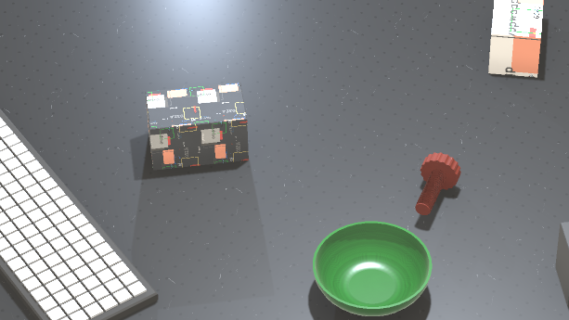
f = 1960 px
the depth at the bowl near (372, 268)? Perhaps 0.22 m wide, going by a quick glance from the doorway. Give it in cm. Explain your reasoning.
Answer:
Physical span ≈ 13.7 cm
Edges: (313, 268), (431, 268)
Apparent span = 431 − 313 = 118 px
Depth = focal length × physical span / apparent span = 1960 × 13.7 / 118 = 227.6 cm
